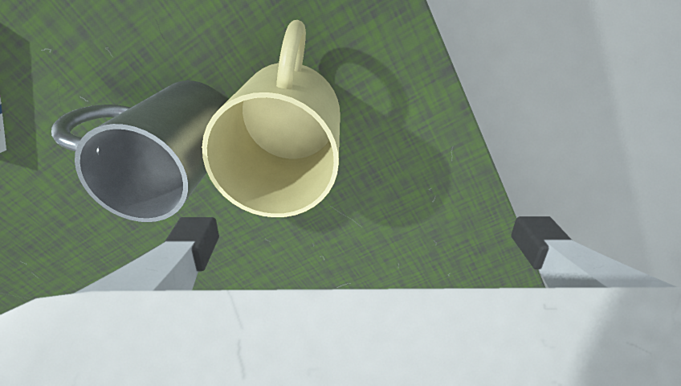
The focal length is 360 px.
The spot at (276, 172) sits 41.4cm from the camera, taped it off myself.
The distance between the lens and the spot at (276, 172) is 41.4cm.
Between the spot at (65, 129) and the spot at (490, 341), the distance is 38.3cm.
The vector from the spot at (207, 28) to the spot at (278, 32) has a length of 7.5cm.
